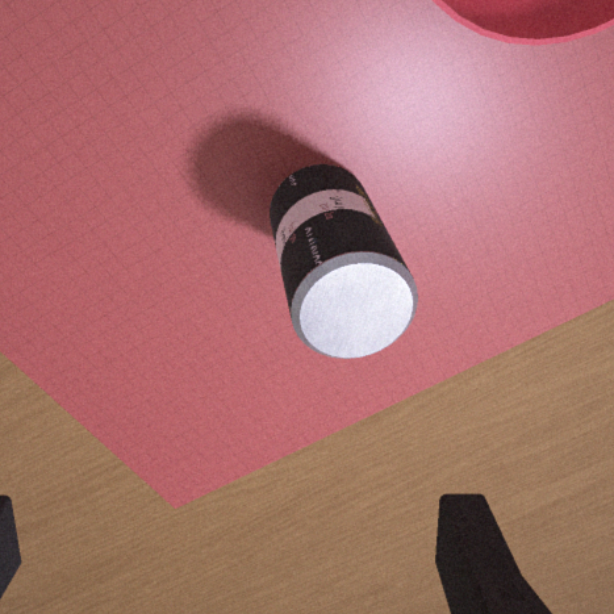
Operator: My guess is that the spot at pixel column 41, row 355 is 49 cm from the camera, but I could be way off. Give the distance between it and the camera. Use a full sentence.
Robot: Seen from the camera, the spot at pixel column 41, row 355 lies at a depth of 44.9 cm.
